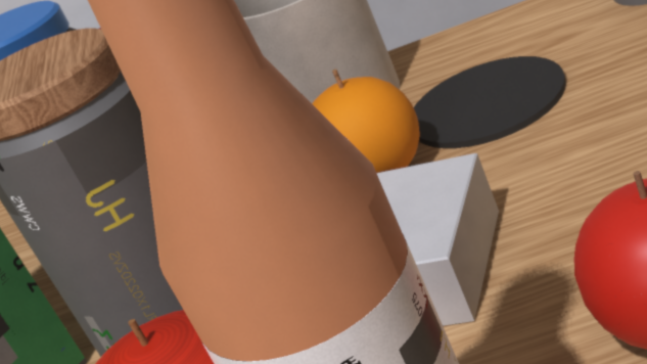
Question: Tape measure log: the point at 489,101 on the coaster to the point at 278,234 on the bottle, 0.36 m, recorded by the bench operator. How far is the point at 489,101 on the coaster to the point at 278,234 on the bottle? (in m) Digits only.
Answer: 0.36

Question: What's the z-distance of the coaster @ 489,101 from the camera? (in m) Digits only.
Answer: 0.593

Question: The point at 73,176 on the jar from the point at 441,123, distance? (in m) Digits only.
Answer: 0.234

